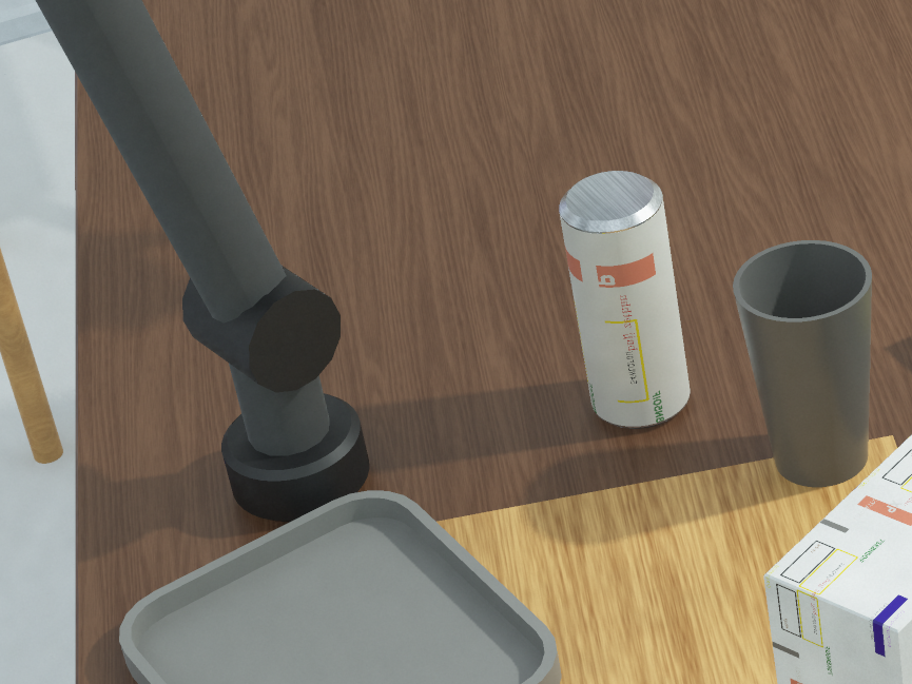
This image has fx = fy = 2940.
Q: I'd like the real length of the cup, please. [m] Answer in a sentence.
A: I'd put the cup at 0.12m.
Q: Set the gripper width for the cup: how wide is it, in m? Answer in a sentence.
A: I'd put it at 0.06m.
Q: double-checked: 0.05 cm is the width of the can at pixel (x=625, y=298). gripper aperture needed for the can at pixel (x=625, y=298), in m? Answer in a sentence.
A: That 0.05 cm doesn't fit this picture. I'd estimate 0.05m.
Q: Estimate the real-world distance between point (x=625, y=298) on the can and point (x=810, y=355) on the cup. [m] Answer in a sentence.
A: It comes to 0.11m.
